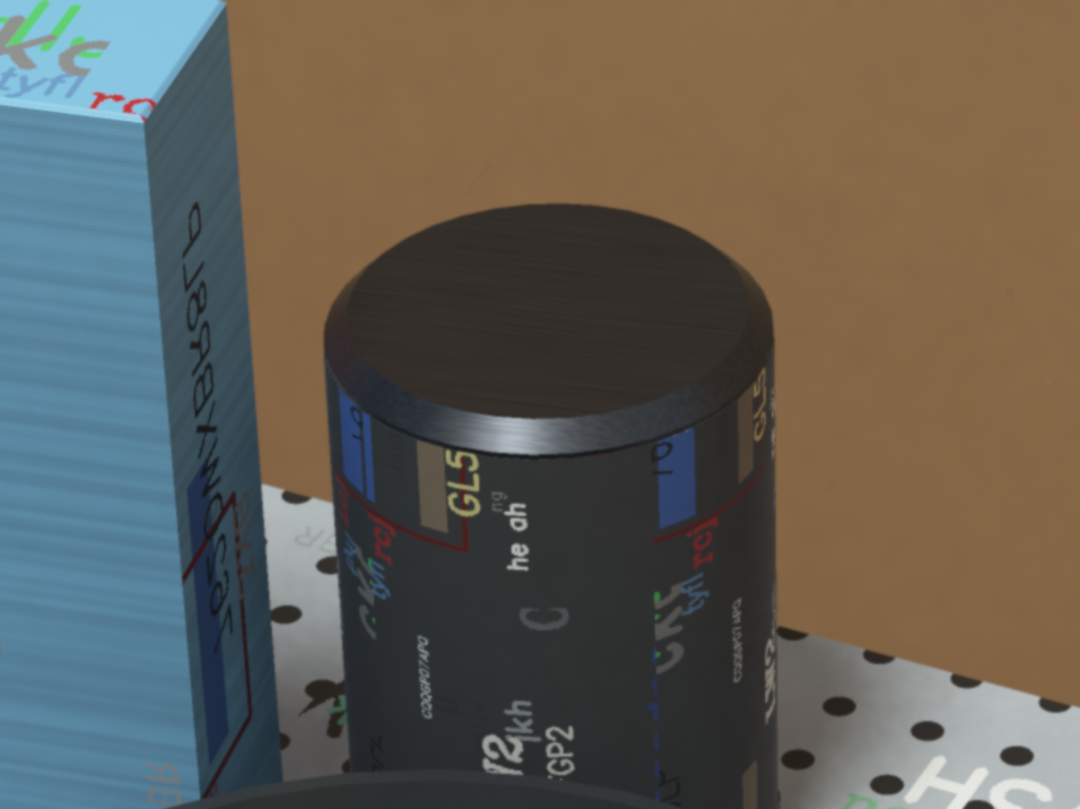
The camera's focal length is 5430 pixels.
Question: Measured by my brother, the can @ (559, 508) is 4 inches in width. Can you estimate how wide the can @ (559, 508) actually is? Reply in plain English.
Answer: It's 4 inches.

